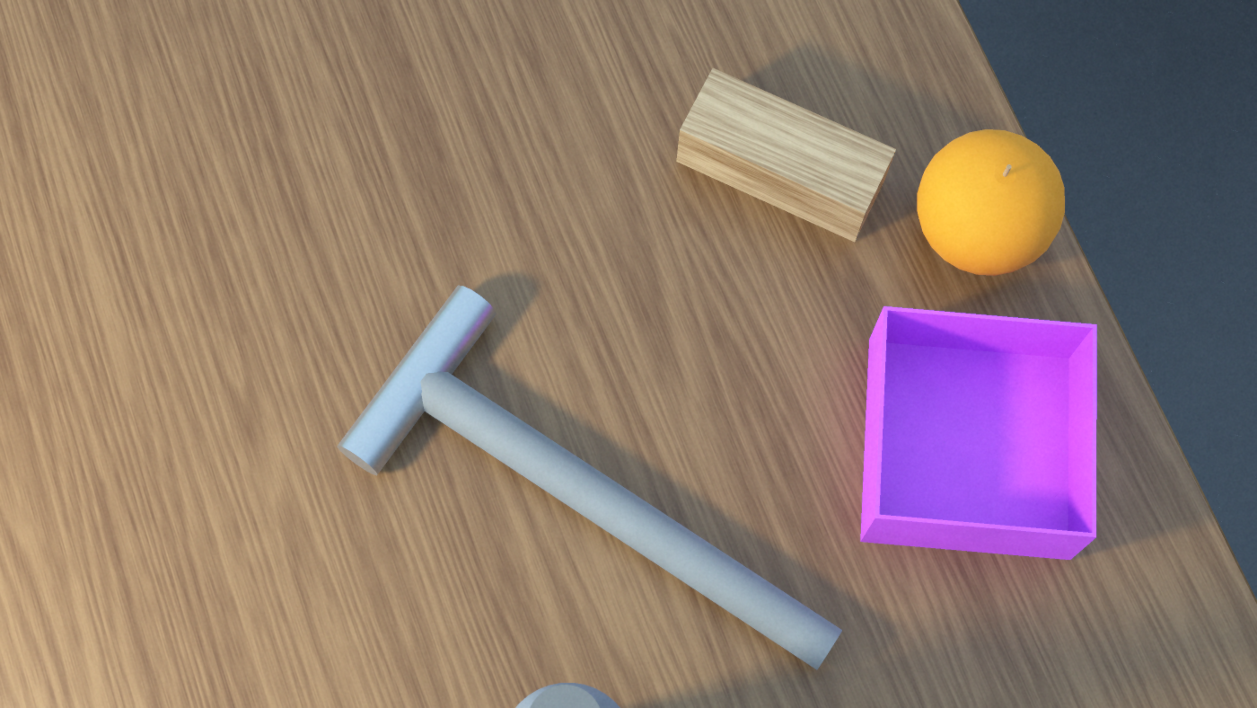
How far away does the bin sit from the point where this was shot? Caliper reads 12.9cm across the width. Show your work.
Physical size ≈ 12.9 cm (from the question)
Edges: (866, 423), (1096, 443)
Size in pixels = √((1096 − 866)² + (443 − 423)²) = 231 px
Focal length ≈ 1830 px
Distance from the camera = focal length × physical size ÷ size in pixels = 1830 × 12.9 ÷ 231 = 102.2 cm
